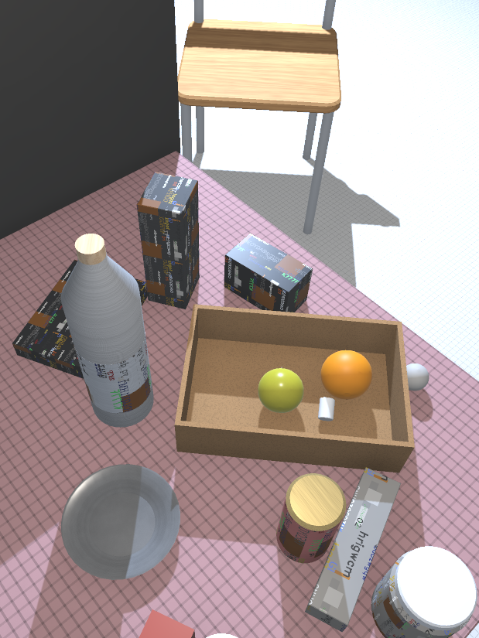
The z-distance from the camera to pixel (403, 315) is 178.3 cm.
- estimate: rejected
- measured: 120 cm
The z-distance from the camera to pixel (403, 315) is 120 cm.
